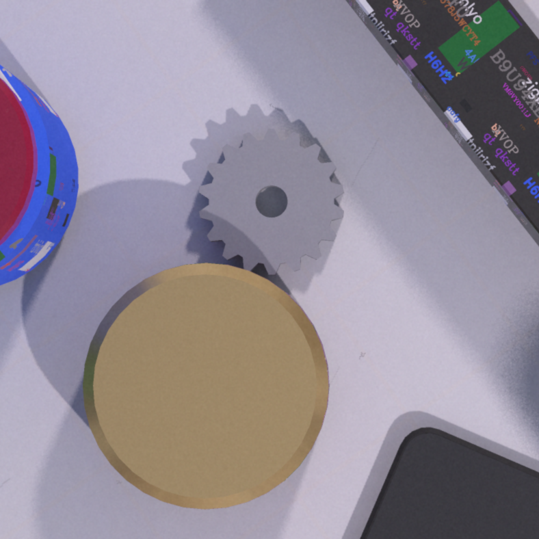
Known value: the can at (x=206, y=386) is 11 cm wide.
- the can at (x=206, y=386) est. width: 11 cm
